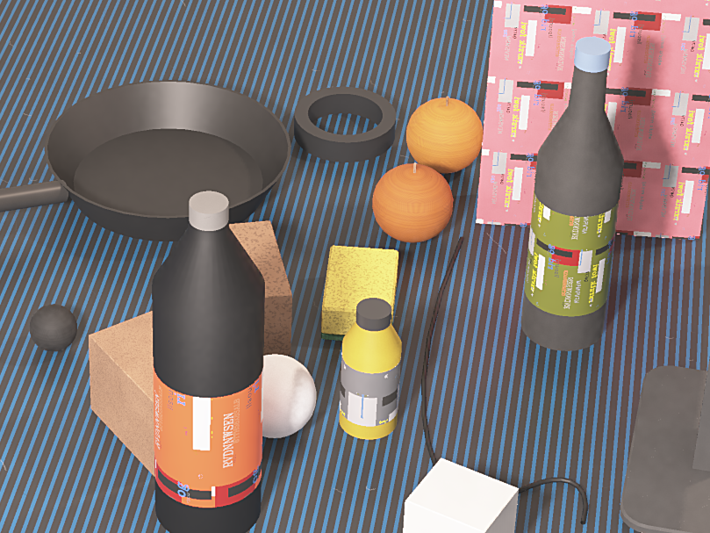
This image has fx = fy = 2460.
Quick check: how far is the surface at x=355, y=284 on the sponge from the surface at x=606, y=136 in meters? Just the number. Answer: 0.28
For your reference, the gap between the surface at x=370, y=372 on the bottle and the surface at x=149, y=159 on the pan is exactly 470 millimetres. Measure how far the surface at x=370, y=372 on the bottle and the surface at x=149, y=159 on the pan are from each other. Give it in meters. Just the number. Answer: 0.47
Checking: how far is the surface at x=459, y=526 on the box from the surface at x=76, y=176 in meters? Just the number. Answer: 0.66
